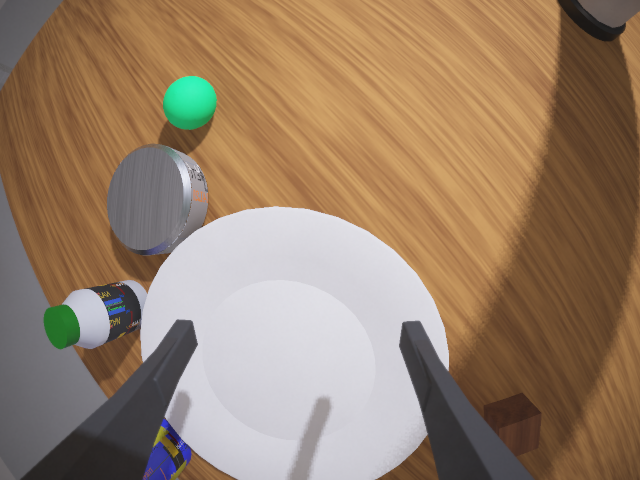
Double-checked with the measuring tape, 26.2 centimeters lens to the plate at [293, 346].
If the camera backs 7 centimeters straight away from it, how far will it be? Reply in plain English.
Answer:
That comes to 33.2 centimeters.
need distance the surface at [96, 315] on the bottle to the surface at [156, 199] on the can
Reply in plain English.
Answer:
10.9 centimeters
